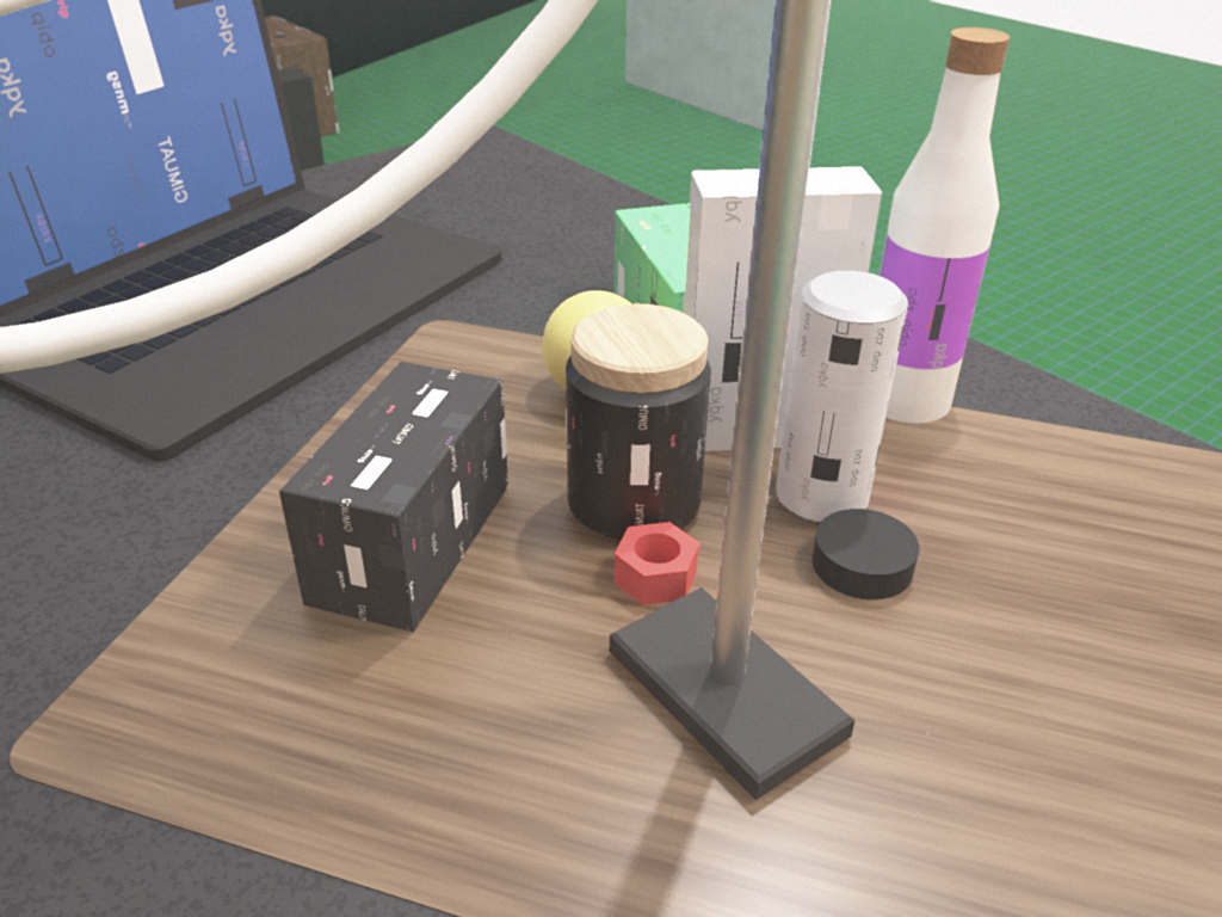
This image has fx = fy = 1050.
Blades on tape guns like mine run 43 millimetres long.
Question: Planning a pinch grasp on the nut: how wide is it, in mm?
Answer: My estimate is 41 millimetres.

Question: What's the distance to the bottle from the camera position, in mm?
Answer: That's 599 millimetres.

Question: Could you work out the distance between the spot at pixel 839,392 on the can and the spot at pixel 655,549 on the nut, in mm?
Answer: Close to 126 millimetres.

